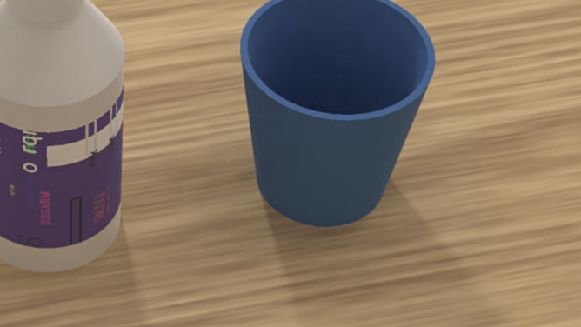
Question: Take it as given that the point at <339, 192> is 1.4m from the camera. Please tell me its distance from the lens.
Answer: The answer is 1.4m.

